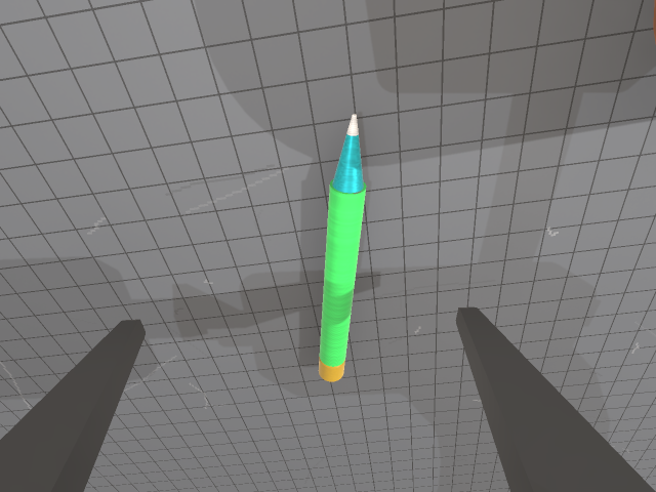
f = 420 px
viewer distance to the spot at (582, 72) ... 4 in
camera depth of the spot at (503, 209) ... 4.9 in
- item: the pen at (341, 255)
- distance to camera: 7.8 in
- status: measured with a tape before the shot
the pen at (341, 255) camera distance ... 7.8 in
